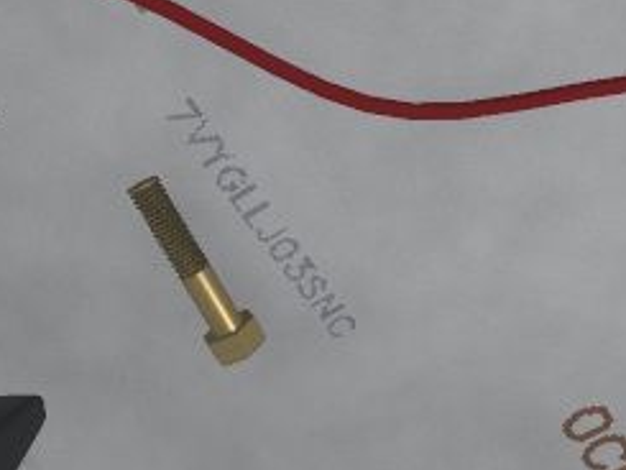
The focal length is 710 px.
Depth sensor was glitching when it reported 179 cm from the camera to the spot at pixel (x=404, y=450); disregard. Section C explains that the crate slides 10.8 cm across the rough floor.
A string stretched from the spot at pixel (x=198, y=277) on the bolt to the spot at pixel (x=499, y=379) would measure 8.2 cm.
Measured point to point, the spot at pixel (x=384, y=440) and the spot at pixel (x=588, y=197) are 8.6 cm apart.
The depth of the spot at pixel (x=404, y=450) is 19.8 cm.
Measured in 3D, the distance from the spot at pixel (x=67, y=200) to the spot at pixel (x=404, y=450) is 11 cm.
